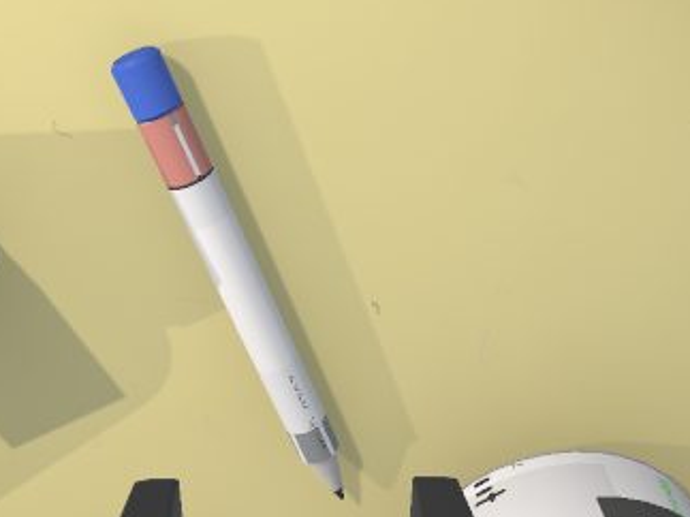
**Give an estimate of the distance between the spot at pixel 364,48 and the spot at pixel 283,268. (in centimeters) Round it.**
about 5cm

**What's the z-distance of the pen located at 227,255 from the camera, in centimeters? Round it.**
about 18cm

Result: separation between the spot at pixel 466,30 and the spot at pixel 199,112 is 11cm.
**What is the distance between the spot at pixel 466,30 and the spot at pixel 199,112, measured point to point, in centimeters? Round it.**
11cm

